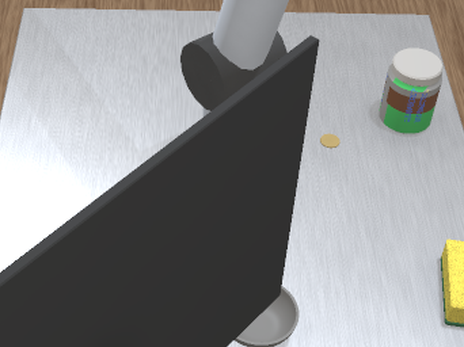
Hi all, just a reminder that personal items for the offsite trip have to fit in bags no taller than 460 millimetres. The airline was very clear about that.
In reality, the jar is 65 millimetres wide.
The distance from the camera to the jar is 1188 millimetres.
